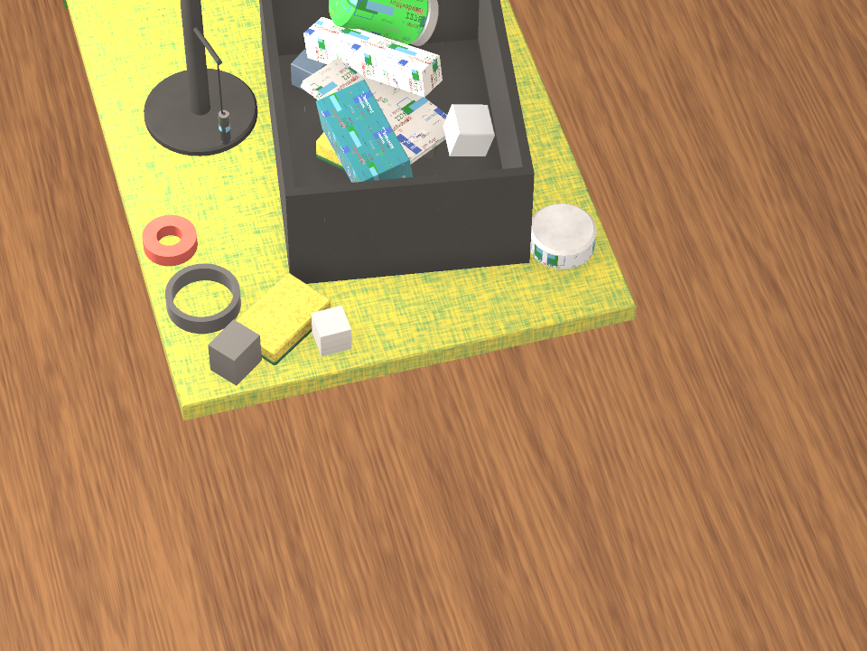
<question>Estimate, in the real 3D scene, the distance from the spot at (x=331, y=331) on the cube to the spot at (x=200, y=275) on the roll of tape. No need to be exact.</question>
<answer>0.2 meters</answer>
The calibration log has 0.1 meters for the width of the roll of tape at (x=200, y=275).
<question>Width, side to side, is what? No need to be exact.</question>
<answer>0.1 meters</answer>
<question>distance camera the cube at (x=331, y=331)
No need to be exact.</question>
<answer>3.3 meters</answer>
